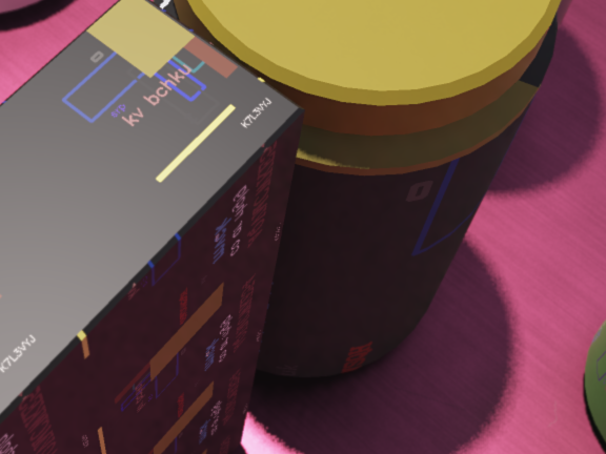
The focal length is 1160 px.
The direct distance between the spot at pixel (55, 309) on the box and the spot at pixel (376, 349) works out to 0.189 m.
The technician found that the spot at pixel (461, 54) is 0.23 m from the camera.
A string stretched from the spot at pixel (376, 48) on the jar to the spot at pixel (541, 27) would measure 0.035 m.
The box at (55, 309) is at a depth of 0.164 m.
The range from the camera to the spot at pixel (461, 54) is 0.23 m.
